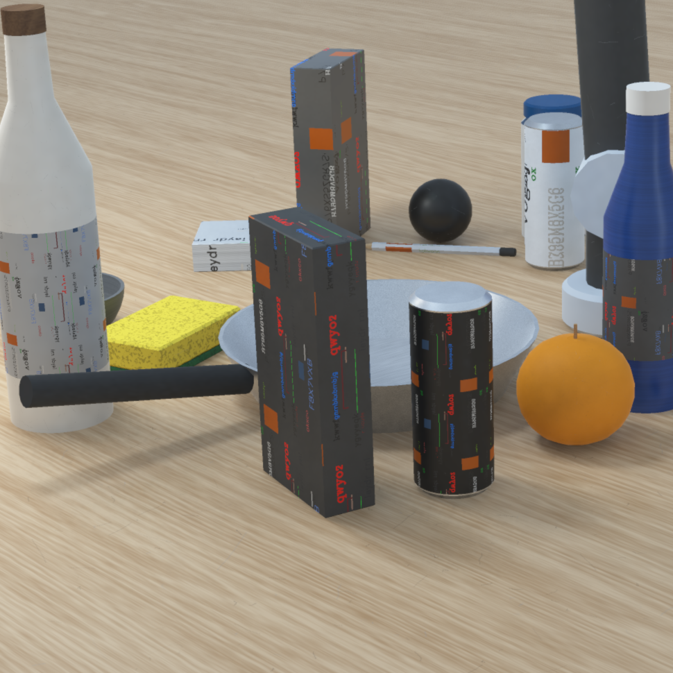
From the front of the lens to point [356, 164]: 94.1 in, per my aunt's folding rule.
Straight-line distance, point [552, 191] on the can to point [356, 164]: 11.7 in.
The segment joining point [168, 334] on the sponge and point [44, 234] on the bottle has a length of 10 in.
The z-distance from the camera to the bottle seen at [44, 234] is 69.2 in.
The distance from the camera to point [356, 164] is 94.1 in.
